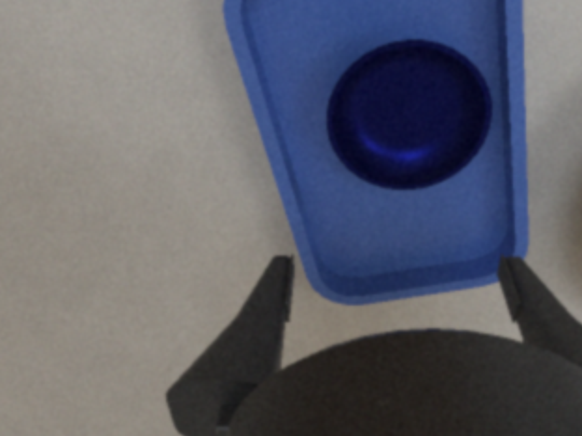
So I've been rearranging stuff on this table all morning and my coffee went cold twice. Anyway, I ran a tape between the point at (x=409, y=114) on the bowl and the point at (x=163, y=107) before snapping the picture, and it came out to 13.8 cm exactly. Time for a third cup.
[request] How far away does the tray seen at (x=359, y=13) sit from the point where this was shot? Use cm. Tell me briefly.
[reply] Depth: 26 cm.
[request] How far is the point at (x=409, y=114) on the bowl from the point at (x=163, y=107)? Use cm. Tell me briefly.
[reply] No need to estimate: it's 13.8 cm.
